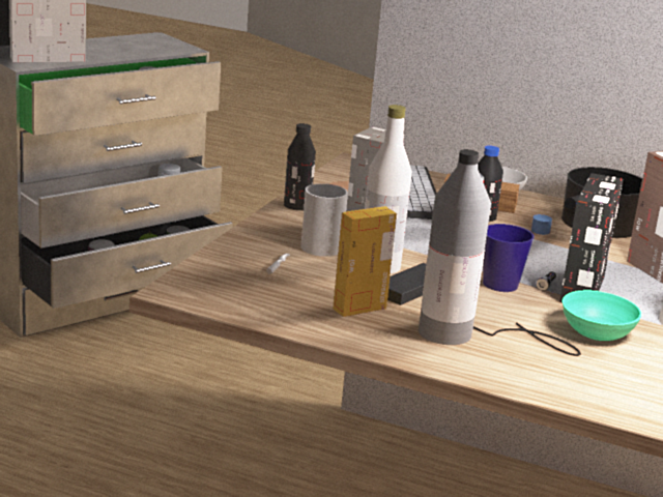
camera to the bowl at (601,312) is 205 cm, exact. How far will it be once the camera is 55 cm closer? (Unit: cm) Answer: 150 cm
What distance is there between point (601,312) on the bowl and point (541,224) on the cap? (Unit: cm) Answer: 39 cm
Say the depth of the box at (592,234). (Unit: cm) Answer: 205 cm
